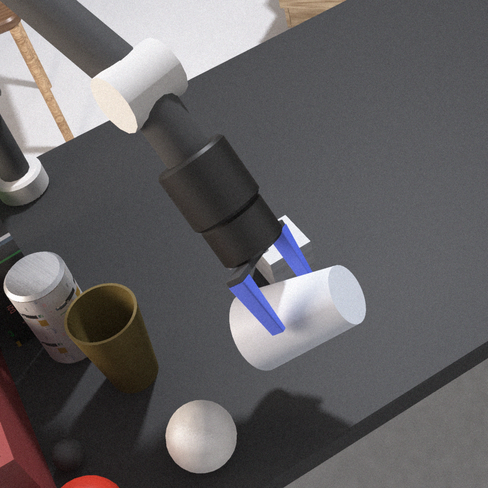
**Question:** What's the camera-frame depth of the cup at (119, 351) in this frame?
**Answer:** 74.2cm

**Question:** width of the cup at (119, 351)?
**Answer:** 6.7cm

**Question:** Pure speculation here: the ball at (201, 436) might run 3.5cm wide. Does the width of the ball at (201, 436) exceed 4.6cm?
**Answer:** yes

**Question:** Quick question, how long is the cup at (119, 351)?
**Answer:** 12.1cm

